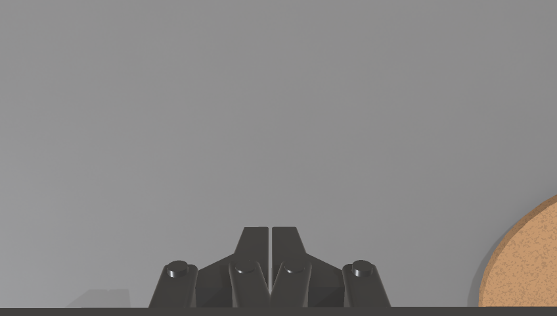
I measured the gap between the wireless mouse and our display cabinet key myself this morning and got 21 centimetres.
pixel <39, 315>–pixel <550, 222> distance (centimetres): 17.5
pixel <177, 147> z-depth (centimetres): 19
